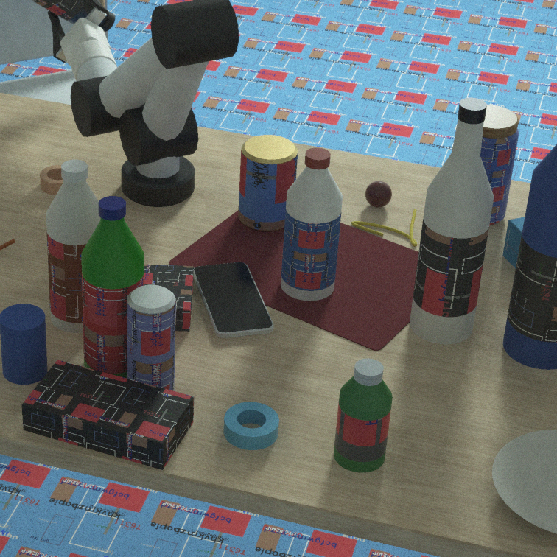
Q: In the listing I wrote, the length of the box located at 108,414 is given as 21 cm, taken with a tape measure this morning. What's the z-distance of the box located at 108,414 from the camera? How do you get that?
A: Real span = 21.0 cm (given)
Opposite edges: (33, 391), (184, 435)
Span in pixels = sqrt((184 - 33)^2 + (435 - 391)^2) = 157 px
Focal length: about 1500 px
Depth = focal length * real span / span in pixels = 1500 * 21.0 / 157 = 200.6 cm
